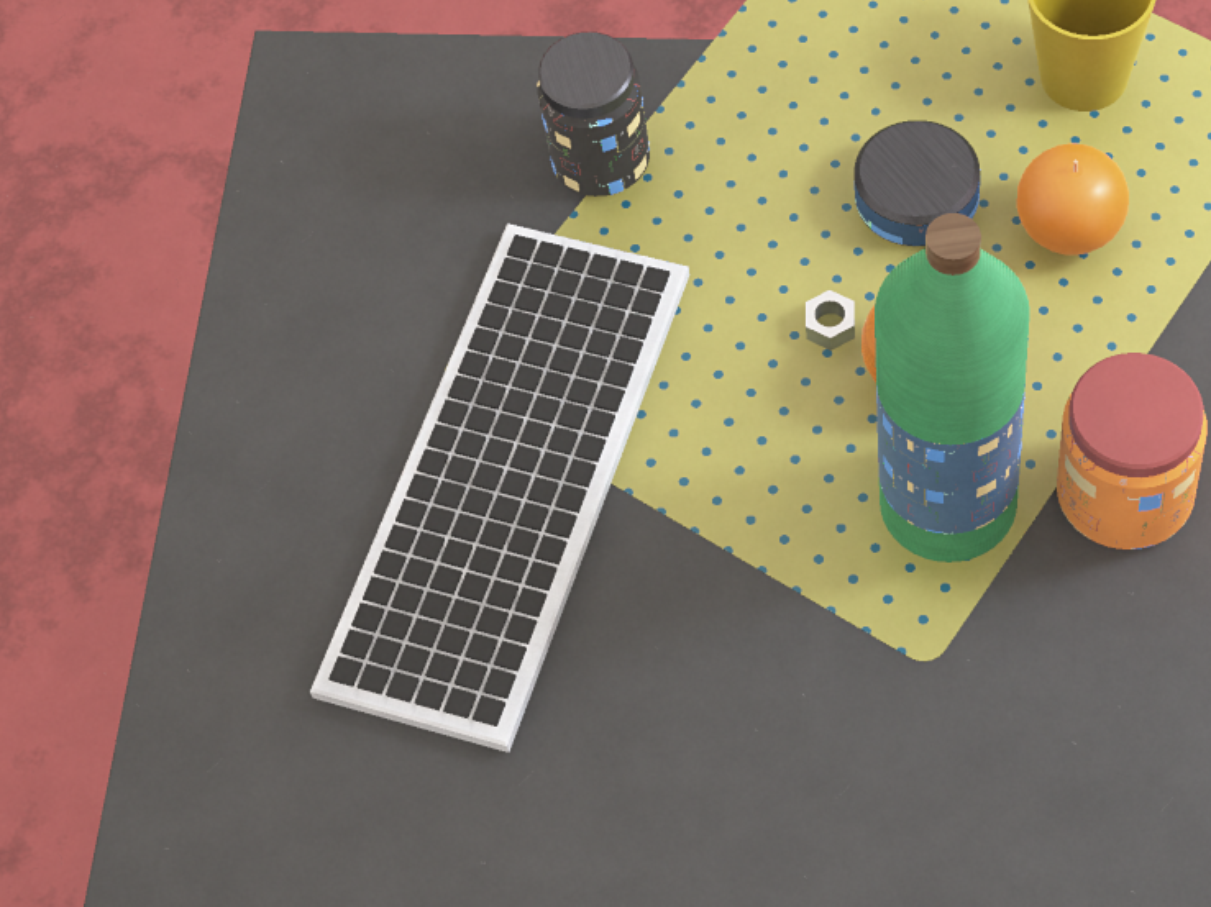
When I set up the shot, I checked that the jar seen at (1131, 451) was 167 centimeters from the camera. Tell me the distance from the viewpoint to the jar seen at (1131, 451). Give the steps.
Depth ≈ 167.0 cm (from the question)
No estimate is needed, so the answer is 167.0 cm.
